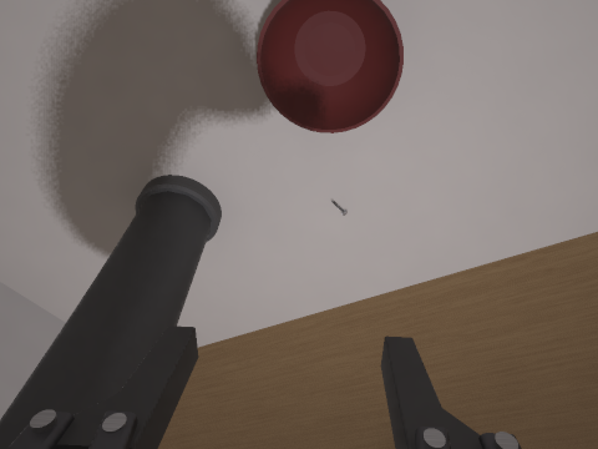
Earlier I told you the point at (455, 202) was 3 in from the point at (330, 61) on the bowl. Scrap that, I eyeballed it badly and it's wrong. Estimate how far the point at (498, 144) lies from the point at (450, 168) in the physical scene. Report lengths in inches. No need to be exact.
2
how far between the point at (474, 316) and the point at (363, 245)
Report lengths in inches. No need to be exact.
51
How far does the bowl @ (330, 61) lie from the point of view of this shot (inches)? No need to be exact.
12
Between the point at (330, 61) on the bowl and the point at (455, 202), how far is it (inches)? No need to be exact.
8
